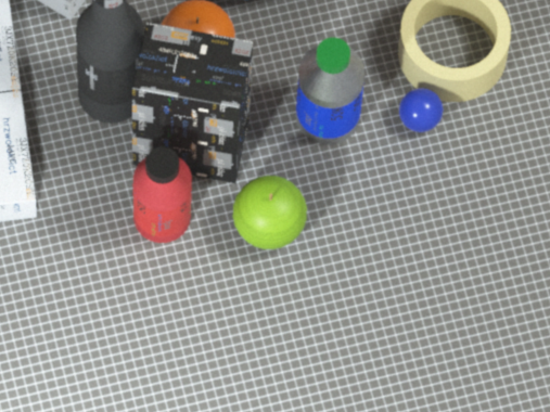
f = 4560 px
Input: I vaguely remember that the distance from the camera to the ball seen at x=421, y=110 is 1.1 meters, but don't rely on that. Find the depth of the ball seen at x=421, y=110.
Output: 4.11 meters
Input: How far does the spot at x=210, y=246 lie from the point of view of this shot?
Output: 4.1 meters
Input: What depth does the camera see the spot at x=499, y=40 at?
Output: 4.13 meters
